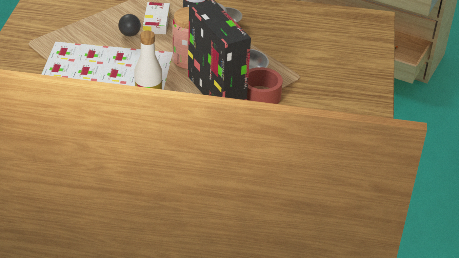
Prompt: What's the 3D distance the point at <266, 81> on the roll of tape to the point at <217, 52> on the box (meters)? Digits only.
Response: 0.21

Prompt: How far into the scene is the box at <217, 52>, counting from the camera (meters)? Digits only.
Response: 1.98

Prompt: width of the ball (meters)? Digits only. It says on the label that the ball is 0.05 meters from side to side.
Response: 0.05

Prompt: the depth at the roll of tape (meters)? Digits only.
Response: 1.96

